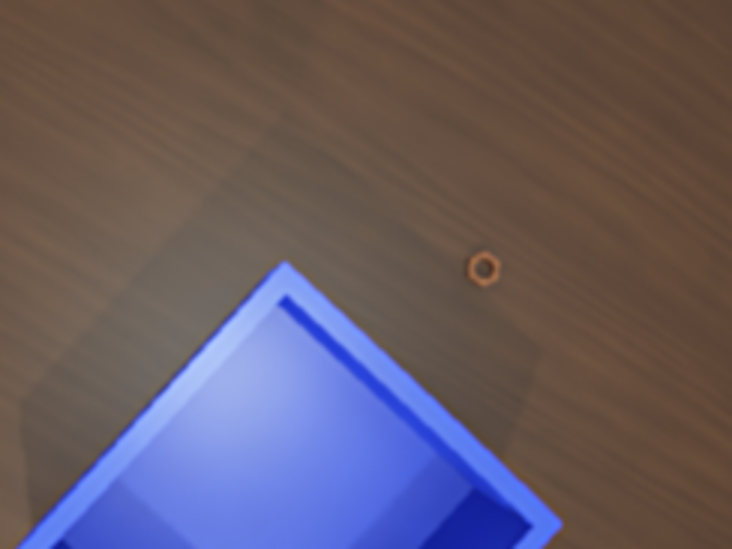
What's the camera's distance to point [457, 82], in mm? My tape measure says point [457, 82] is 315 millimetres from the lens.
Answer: 315
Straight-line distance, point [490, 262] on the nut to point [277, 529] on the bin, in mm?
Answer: 108
